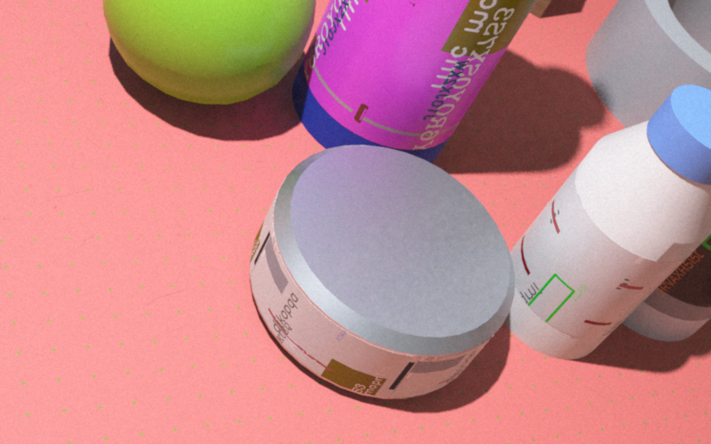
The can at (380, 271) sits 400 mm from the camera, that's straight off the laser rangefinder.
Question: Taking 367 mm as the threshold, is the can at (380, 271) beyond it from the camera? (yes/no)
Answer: Yes

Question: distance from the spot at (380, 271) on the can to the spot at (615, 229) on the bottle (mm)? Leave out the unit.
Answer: 96

